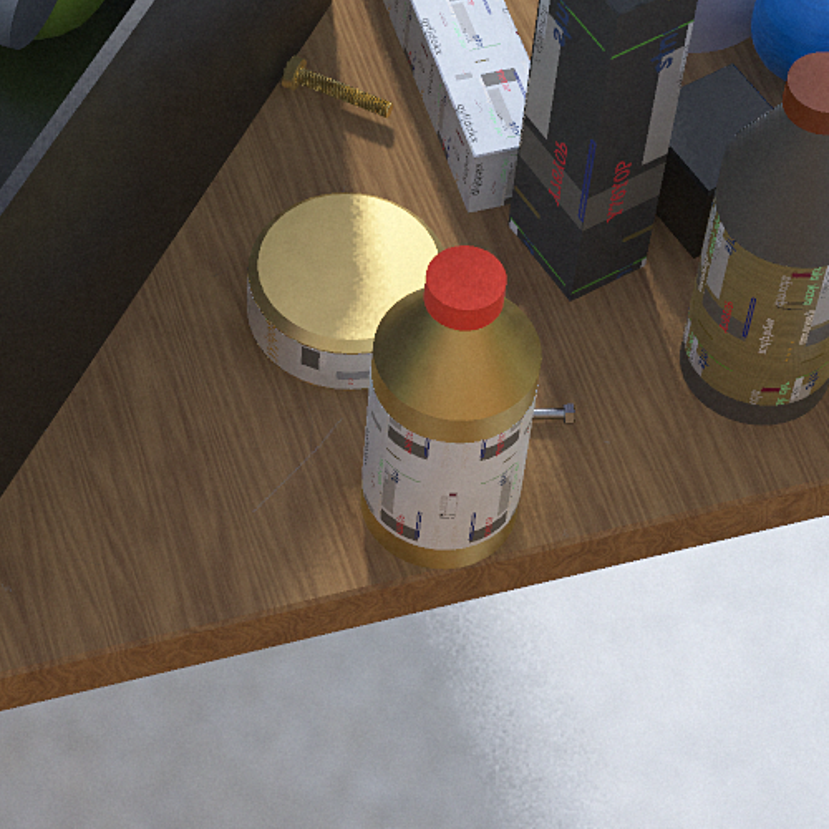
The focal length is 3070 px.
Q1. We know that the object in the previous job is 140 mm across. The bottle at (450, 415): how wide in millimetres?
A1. 63

